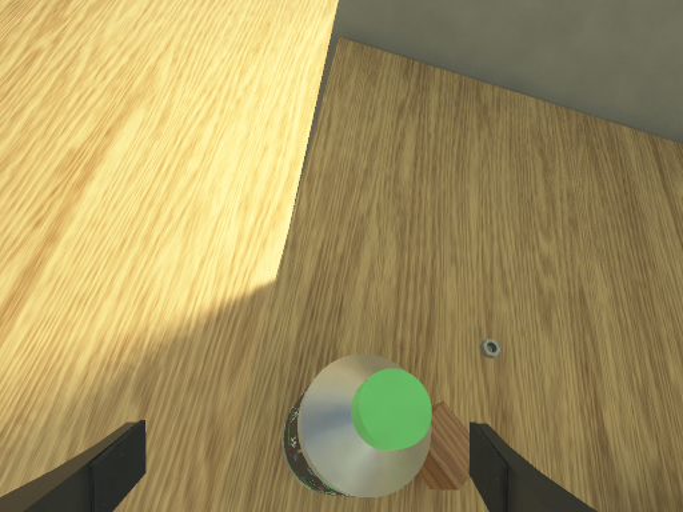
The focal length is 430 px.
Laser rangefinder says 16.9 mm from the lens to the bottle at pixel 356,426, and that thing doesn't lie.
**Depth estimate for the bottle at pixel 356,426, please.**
About 16.9 centimetres, going by the photo. Is 16.9 mm a typo?

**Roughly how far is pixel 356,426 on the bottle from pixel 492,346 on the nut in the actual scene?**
20 centimetres.

